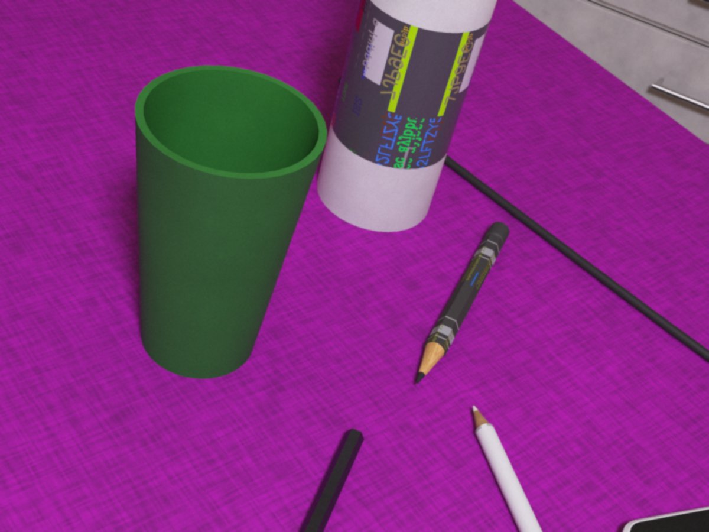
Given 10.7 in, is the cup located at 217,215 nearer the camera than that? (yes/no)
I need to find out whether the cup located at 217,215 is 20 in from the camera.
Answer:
no
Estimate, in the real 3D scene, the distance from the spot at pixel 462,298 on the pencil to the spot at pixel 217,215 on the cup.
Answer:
6.4 in
